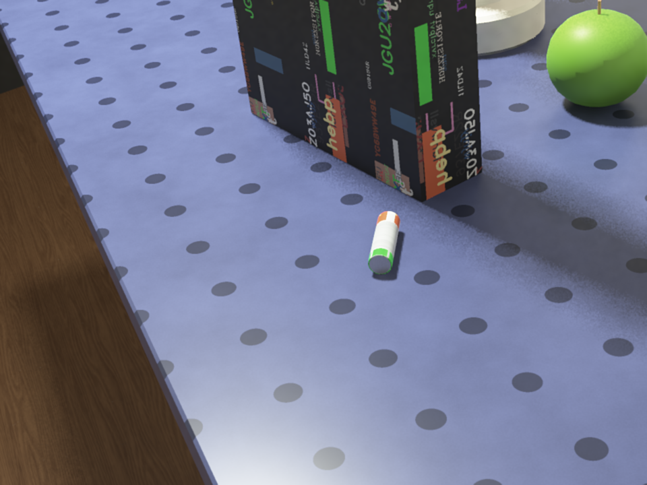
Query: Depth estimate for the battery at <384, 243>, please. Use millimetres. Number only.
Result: 620
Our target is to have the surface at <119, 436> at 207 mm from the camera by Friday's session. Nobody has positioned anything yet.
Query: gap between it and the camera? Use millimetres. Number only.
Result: 1920
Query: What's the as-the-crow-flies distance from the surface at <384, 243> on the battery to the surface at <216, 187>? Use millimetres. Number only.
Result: 165
